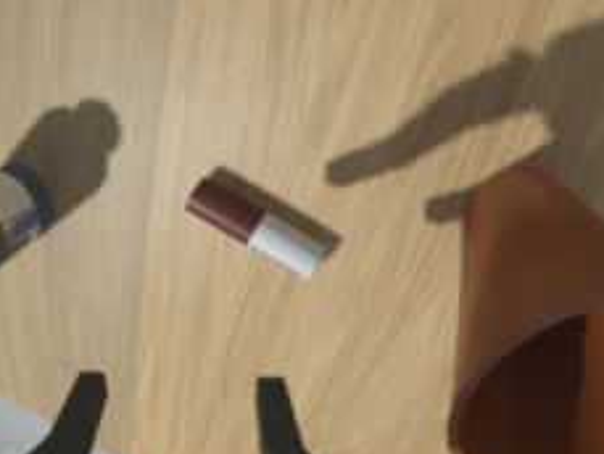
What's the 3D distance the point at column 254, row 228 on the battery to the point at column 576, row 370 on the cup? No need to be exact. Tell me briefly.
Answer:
approx 6 in
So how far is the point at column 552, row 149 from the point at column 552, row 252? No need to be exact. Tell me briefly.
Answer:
Estimated: 3 in.
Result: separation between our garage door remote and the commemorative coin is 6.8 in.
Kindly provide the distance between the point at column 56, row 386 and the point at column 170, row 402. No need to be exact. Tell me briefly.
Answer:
That's roughly 5 in.
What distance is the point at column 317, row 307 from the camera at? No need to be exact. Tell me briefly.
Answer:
Depth: 9 in.
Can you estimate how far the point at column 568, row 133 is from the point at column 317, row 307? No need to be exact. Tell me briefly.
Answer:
roughly 6 in
